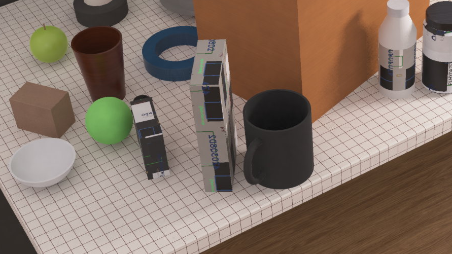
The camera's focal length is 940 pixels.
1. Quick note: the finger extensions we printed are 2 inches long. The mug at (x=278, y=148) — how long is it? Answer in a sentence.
The true length of the mug at (x=278, y=148), not its pixel size, is 5.2 inches.
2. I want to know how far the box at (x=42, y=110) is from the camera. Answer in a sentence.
The camera sees the box at (x=42, y=110) at a depth of 52 inches.
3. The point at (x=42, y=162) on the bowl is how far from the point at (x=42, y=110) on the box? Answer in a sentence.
Measured in 3D, the distance from the point at (x=42, y=110) on the box to the point at (x=42, y=162) on the bowl is 2.9 inches.
